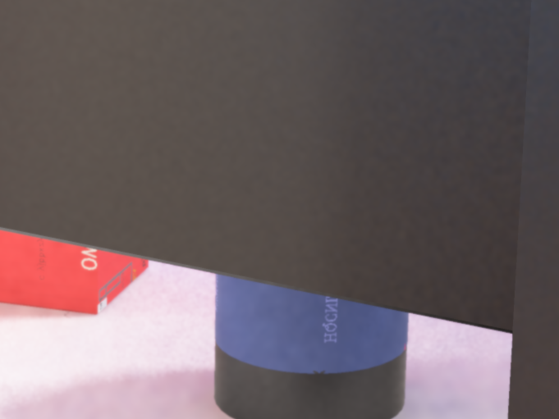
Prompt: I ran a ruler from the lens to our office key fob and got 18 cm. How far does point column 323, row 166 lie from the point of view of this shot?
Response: 39 cm

